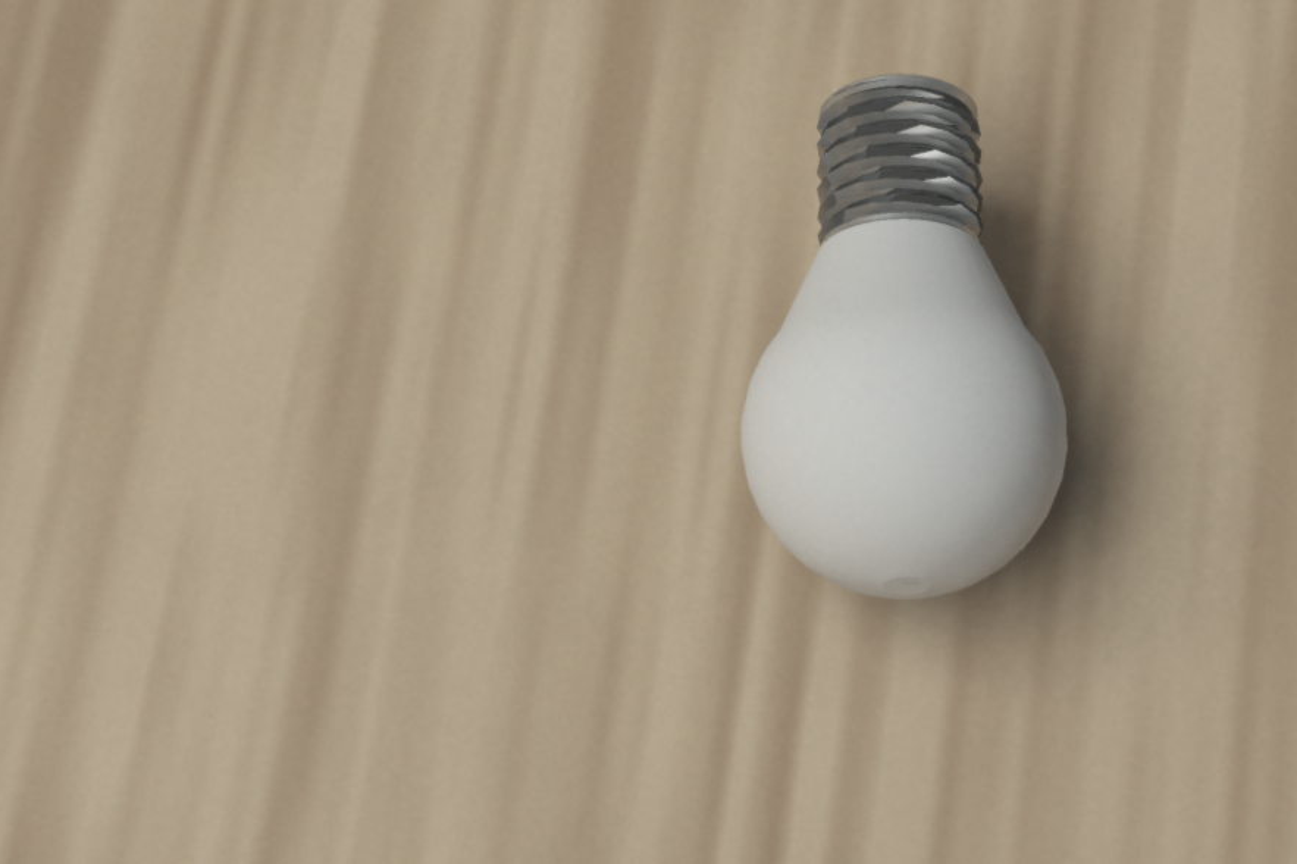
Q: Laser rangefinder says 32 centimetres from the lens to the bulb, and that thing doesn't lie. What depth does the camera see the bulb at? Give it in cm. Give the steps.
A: Depth ≈ 32.0 cm, as given
Answer: 32.0 cm
